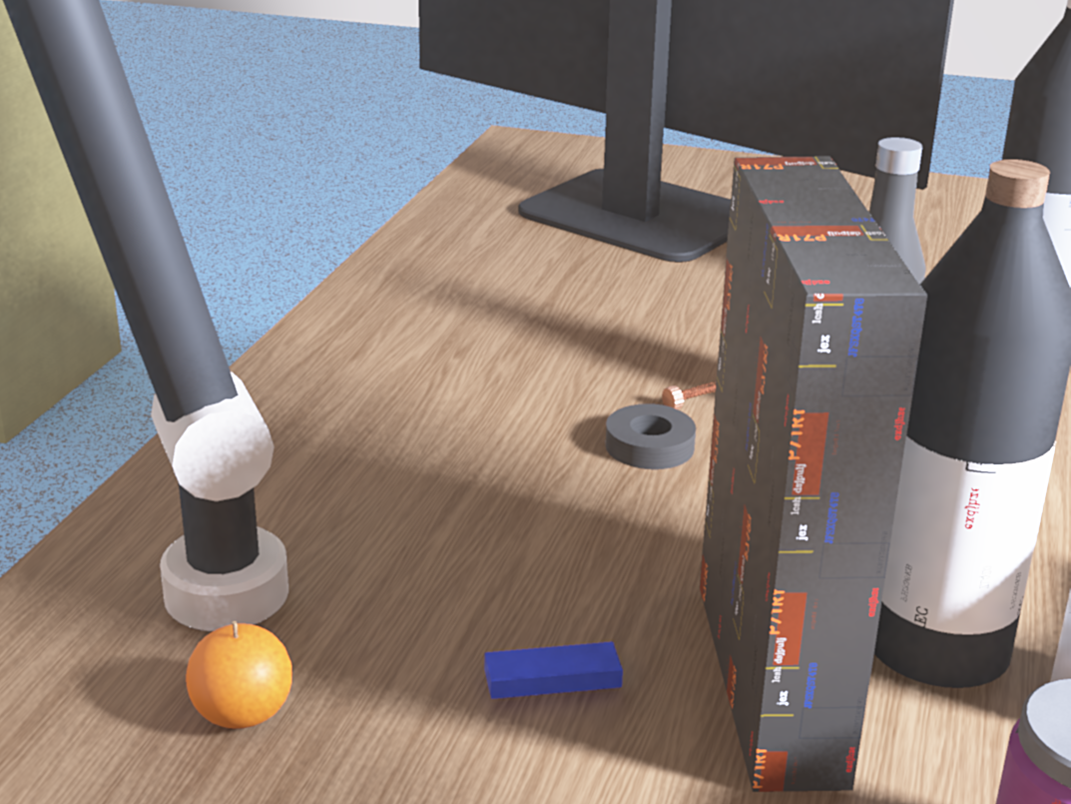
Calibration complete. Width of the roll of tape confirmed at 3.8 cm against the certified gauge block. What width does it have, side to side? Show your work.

Real size ≈ 3.8 cm (from the question)
Answer: 3.8 cm
